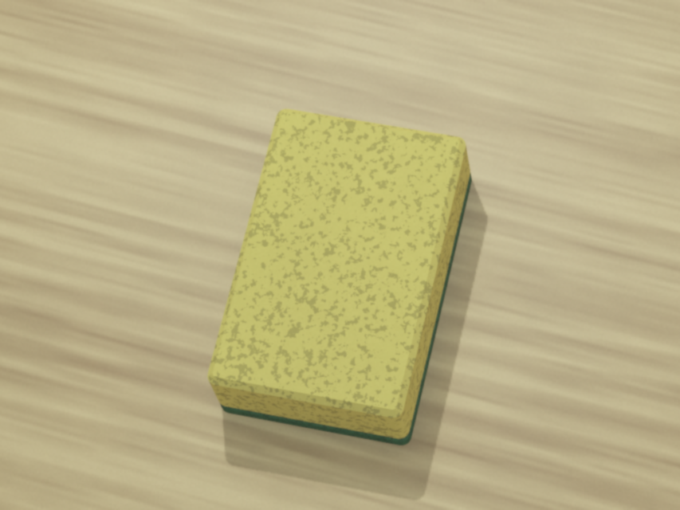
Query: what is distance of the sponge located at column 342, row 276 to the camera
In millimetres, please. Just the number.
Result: 825
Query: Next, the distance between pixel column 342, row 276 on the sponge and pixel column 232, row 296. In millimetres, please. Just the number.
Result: 36
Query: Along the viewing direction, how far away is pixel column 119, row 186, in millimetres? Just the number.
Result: 881
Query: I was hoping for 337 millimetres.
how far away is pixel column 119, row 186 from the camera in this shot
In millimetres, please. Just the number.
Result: 881
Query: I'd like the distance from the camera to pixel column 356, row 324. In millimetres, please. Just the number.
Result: 818
